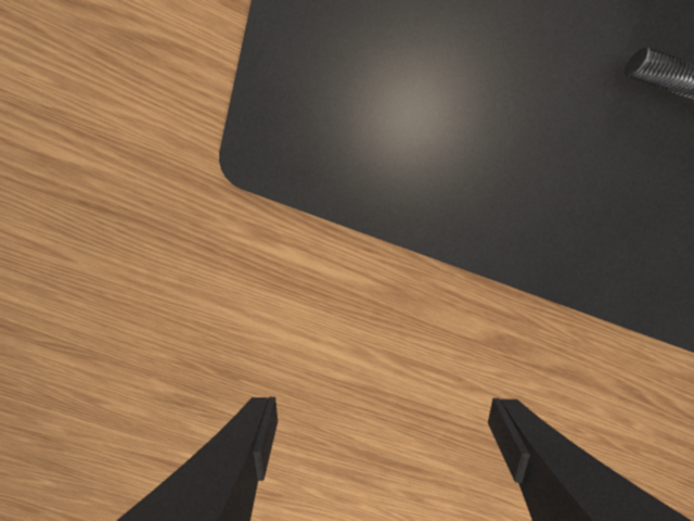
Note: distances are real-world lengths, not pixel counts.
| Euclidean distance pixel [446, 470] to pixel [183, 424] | 0.207 m |
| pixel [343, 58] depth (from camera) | 0.162 m |
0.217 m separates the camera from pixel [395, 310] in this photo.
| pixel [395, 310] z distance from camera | 0.217 m |
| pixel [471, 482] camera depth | 0.275 m |
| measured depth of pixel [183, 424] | 0.26 m |
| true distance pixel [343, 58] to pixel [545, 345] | 0.211 m |
